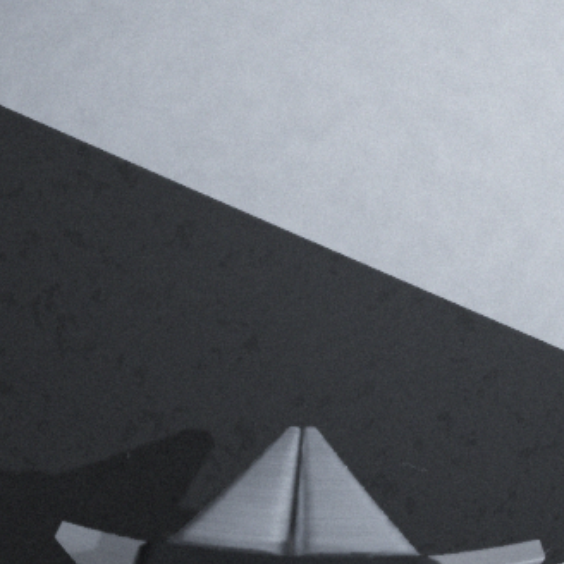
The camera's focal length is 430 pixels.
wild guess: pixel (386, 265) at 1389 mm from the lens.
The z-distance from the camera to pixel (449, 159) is 833 mm.
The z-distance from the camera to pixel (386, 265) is 852 mm.
